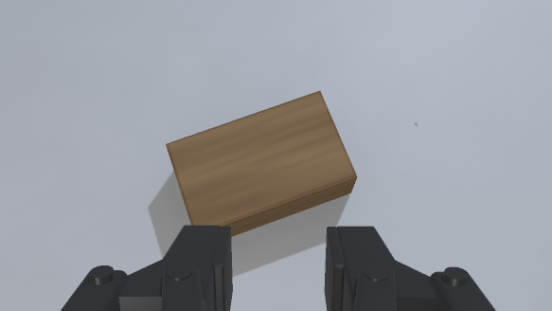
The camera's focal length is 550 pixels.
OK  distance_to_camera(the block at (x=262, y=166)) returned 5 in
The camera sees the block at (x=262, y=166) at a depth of 5 in.
